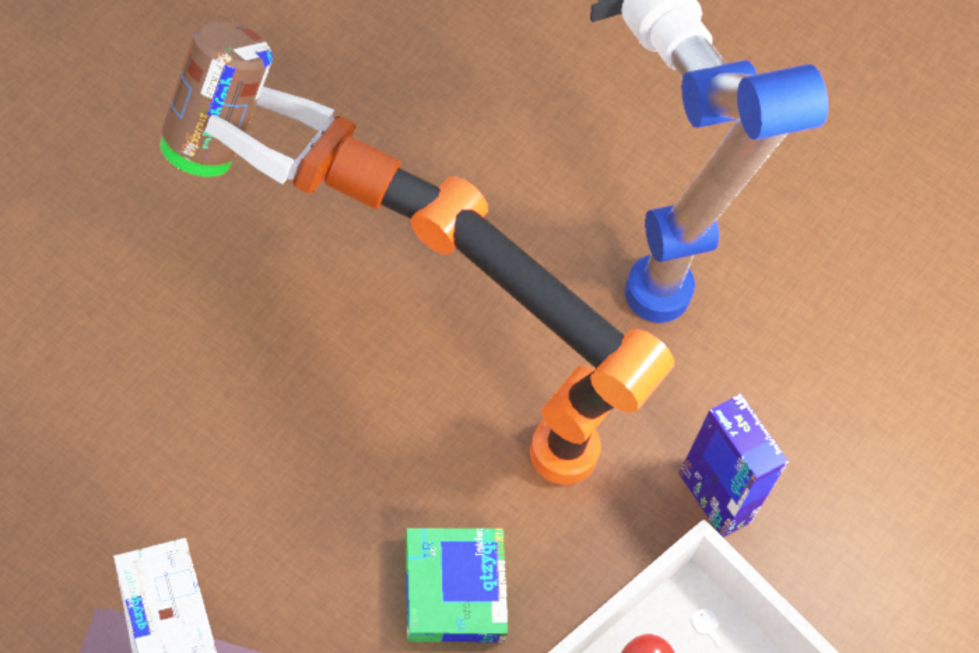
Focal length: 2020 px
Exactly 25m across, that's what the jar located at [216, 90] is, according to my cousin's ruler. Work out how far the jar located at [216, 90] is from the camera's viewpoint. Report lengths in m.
roughly 2.1m
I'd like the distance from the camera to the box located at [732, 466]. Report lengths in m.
roughly 2.08m
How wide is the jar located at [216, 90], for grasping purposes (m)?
Roughly 0.08m. The 25m figure must have the wrong number or unit.
